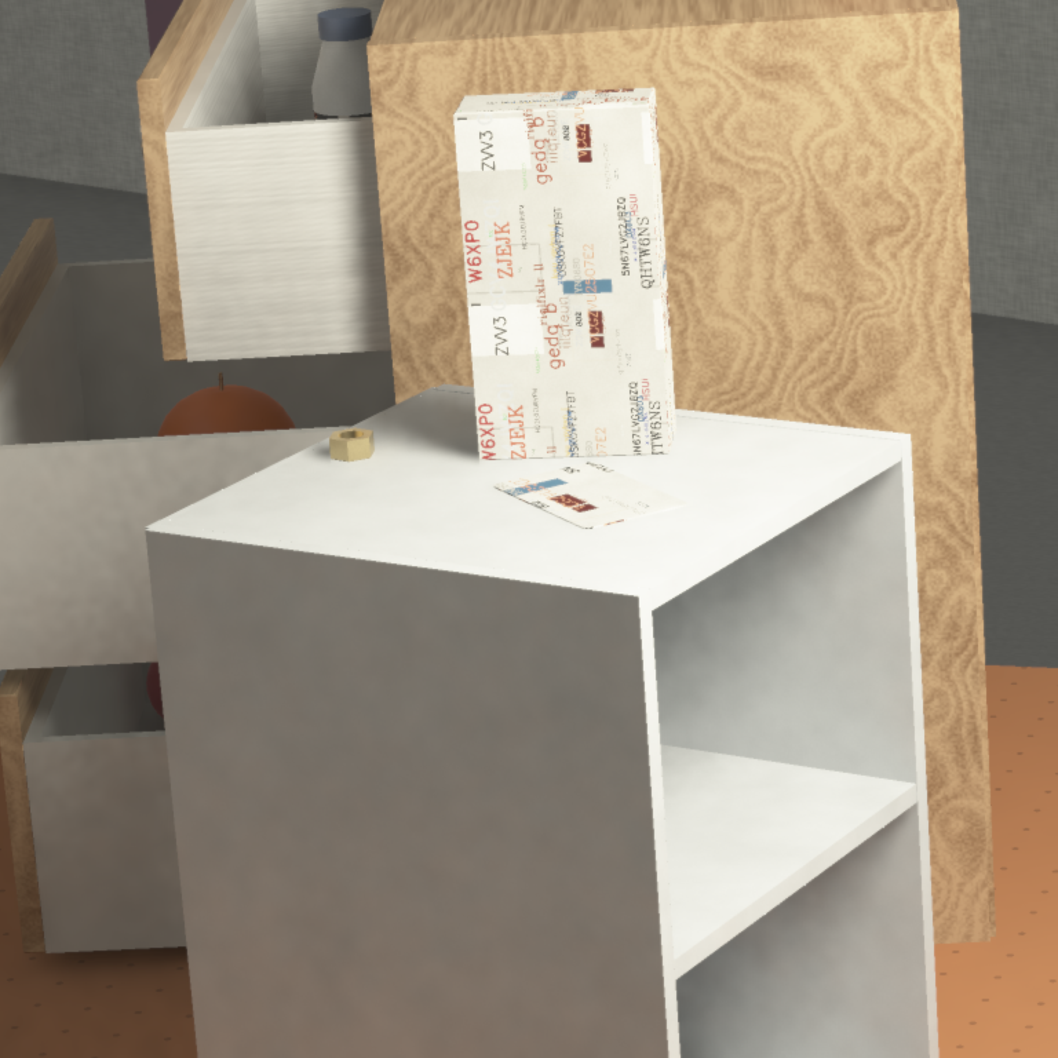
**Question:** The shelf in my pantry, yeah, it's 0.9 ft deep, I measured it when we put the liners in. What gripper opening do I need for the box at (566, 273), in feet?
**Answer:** 0.3 ft

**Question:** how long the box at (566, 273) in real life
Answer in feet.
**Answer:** 0.6 ft

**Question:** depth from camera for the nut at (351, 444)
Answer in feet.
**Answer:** 7 ft

